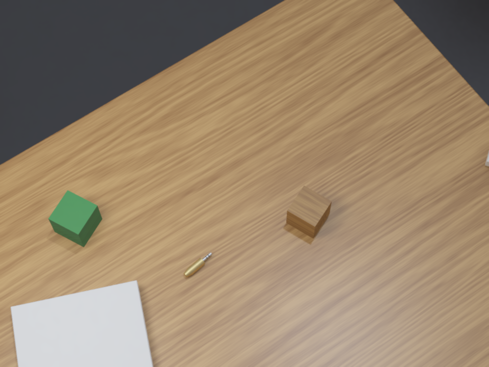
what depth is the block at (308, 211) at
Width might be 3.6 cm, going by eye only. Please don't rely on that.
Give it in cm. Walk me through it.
True size: about 4.4 cm
Edges: (292, 202), (324, 221)
Apparent size = sqrt((324 - 292)^2 + (221 - 202)^2) = 37 px
Focal length: about 990 px
Depth = focal length * true size / apparent size = 990 * 4.4 / 37 = 117.7 cm
